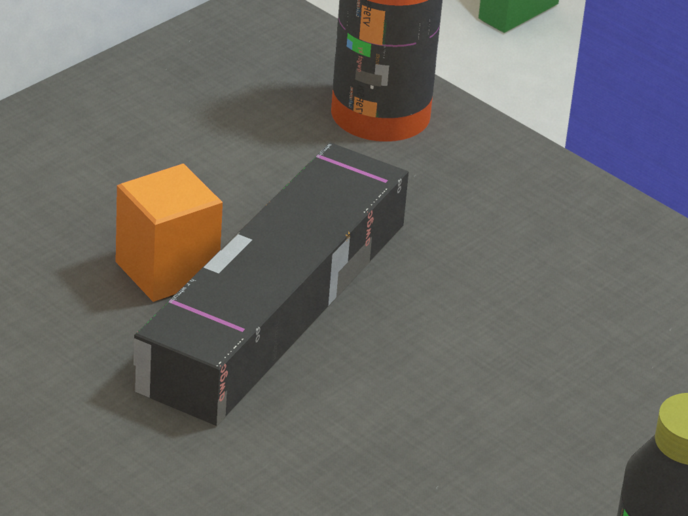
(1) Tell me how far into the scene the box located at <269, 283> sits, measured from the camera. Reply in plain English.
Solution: Somewhere near 4.1 ft.
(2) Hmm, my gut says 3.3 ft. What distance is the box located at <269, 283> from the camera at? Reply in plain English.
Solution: Around 4.1 ft.
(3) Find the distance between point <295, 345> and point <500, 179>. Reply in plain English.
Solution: Close to 0.6 ft.
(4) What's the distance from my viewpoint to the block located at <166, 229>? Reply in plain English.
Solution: Approximately 4.2 ft.
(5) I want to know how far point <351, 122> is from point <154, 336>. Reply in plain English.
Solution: Just about 0.8 ft.
